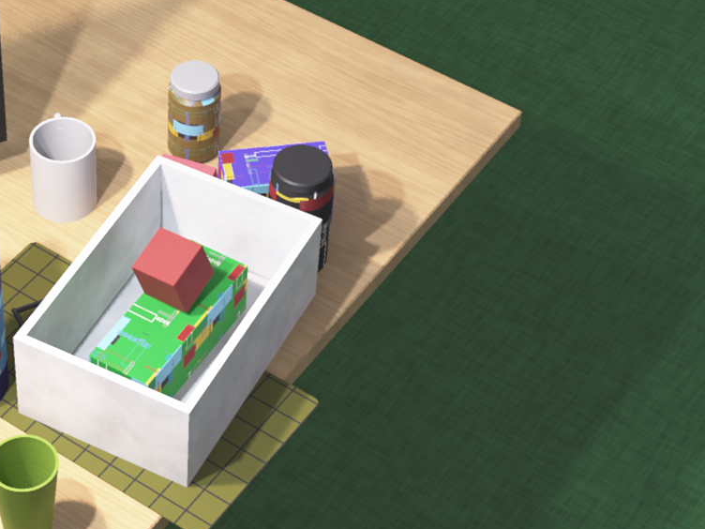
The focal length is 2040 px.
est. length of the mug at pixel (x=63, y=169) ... 12 cm
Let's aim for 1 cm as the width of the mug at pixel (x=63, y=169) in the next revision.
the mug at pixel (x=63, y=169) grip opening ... 7 cm
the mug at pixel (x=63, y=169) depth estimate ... 227 cm
